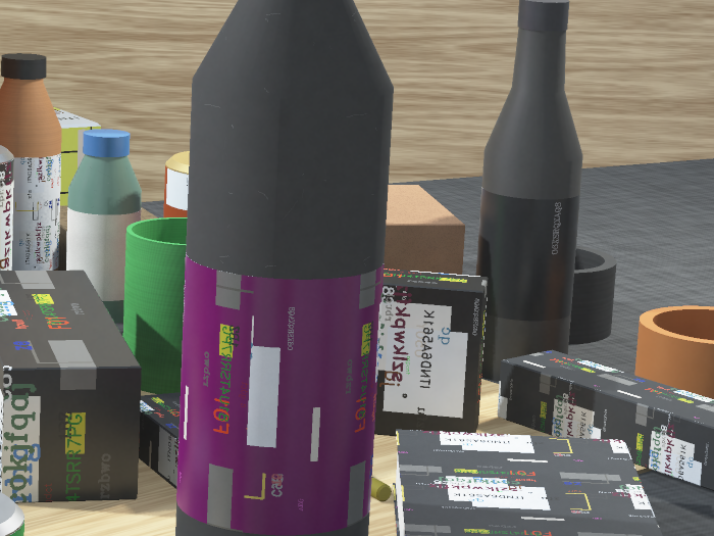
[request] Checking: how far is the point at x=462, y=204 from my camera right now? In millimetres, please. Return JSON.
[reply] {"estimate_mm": 1987}
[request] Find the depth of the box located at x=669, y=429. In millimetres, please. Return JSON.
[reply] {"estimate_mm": 1287}
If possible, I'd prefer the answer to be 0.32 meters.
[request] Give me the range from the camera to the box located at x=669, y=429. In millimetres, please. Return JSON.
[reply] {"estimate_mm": 1287}
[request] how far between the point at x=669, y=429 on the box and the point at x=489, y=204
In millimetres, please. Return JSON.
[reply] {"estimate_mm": 225}
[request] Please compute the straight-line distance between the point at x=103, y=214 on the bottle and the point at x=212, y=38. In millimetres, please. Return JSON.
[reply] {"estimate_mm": 2288}
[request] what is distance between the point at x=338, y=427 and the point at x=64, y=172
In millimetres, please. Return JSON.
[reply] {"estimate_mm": 2393}
